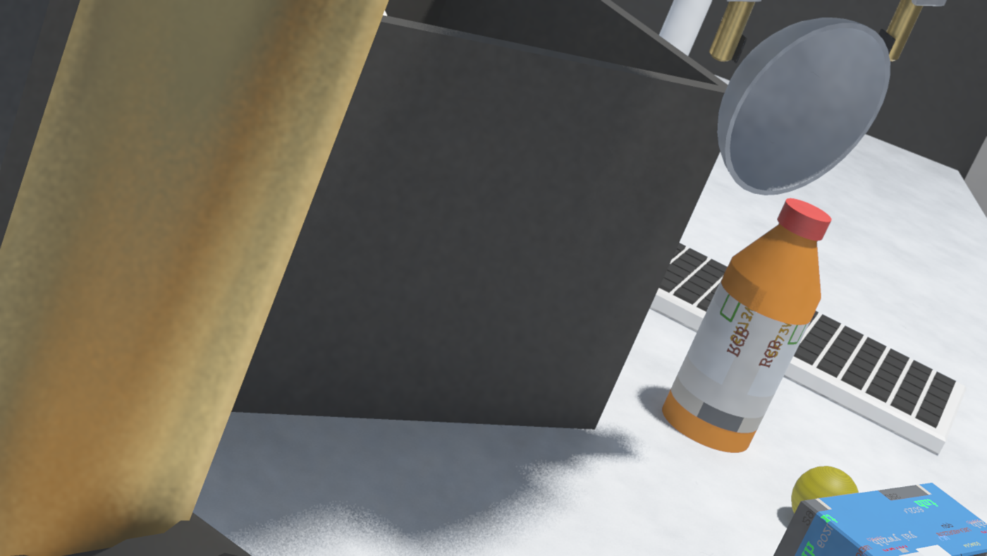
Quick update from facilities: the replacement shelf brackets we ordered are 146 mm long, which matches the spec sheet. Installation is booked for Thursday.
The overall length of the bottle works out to 162 mm.
